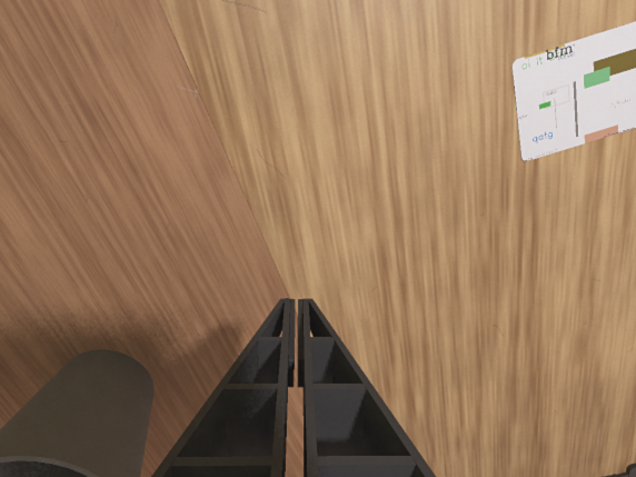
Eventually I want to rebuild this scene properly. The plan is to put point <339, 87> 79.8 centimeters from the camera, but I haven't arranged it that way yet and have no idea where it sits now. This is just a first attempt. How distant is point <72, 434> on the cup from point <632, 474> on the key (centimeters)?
40.1 cm
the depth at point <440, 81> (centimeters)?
21.8 cm
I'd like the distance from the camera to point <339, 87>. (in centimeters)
21.5 cm
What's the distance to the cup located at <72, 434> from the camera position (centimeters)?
19.5 cm
